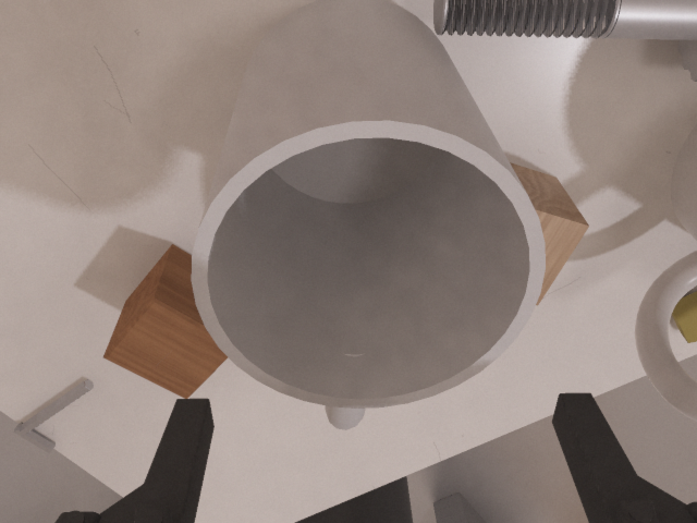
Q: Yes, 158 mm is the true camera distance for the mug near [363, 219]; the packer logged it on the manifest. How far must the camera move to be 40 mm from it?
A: Going by the figure you gave, it's 118 mm.
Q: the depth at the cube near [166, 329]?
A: It's 158 mm away.
